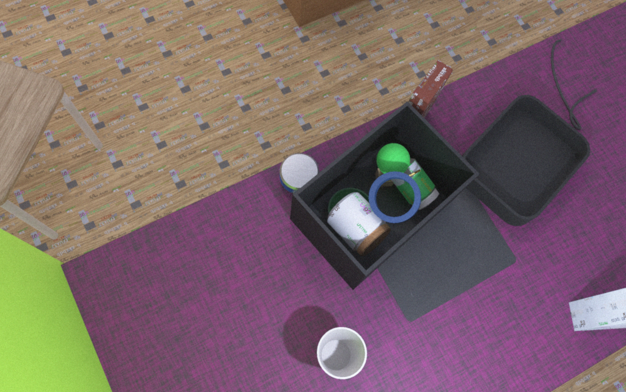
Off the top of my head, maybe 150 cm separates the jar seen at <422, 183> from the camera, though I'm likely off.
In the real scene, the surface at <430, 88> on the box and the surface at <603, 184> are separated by 49.5 cm, point to point.
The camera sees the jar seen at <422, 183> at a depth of 116.1 cm.
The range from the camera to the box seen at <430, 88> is 111.2 cm.
